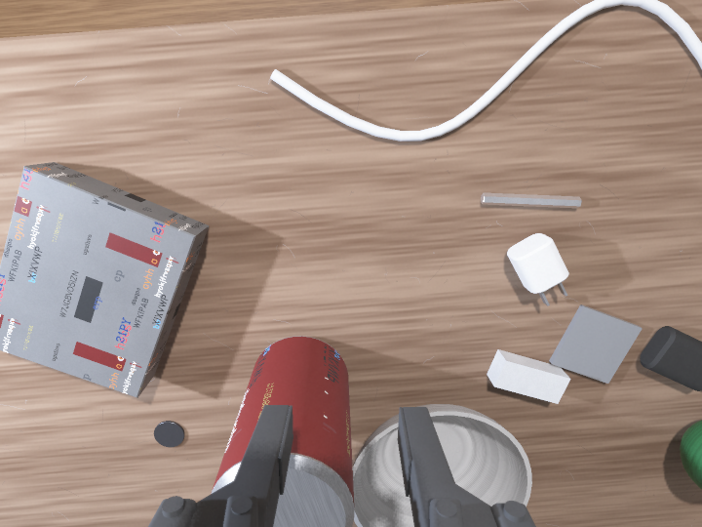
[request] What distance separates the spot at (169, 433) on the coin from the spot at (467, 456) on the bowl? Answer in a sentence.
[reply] Measured point to point, the spot at (169, 433) on the coin and the spot at (467, 456) on the bowl are 21.8 cm apart.
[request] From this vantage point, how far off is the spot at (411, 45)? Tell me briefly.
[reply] The depth of the spot at (411, 45) is 25.8 cm.
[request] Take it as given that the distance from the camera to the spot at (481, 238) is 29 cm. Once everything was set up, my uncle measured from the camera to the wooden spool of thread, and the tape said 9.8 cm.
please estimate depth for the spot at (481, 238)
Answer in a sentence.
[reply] In camera coordinates, the spot at (481, 238) has a depth of 29 cm.
